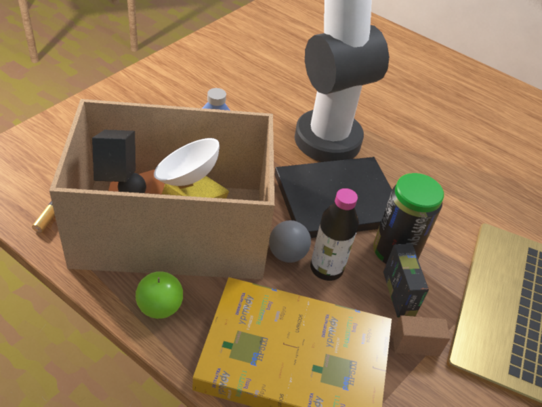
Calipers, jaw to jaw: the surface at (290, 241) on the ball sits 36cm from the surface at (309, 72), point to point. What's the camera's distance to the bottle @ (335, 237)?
That's 96.6cm.
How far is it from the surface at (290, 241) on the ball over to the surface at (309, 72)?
Using the given value, 36cm.
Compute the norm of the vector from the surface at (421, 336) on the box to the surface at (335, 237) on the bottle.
Straight line: 20.1cm.
